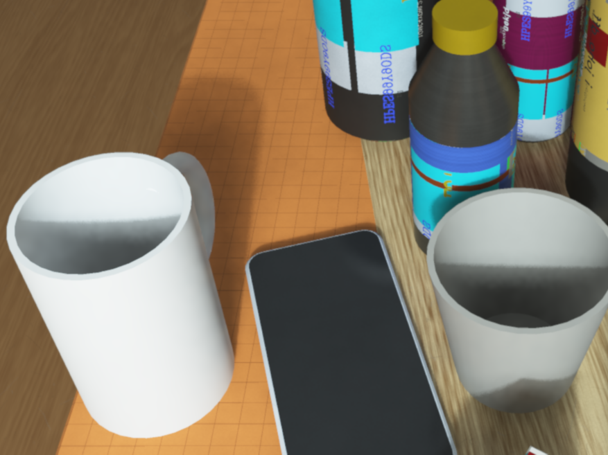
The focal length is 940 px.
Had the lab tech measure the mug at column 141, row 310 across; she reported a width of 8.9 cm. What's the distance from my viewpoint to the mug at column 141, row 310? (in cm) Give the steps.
Physical size = 8.9 cm, as given
Opposite edges: (38, 307), (215, 284)
Size in pixels = √((215 - 38)² + (307 - 284)²) = 178 px
Distance = focal length × physical size / size in pixels = 940 × 8.9 / 178 = 47.0 cm
